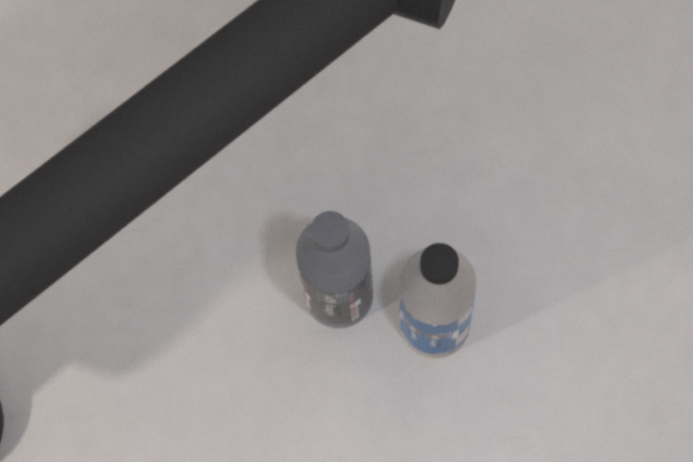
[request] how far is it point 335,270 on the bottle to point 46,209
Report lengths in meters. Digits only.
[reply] 0.27
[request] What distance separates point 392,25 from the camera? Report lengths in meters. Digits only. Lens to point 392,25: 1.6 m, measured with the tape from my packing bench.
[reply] 1.6
